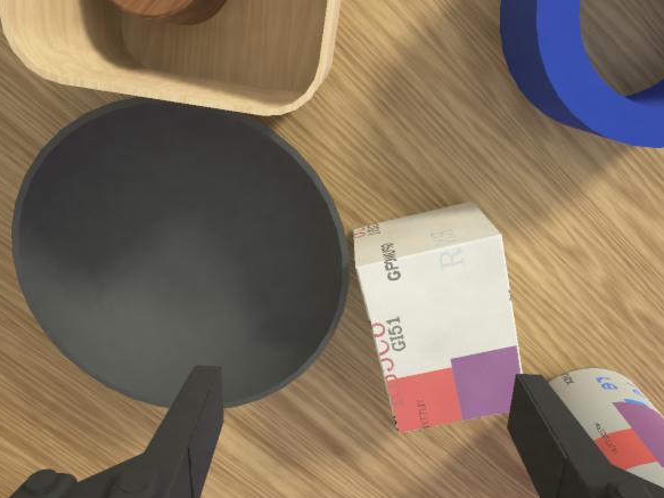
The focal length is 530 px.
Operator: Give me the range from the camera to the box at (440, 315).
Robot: 226 mm
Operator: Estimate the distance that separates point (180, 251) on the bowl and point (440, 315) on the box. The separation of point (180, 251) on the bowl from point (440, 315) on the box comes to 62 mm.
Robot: 62 mm
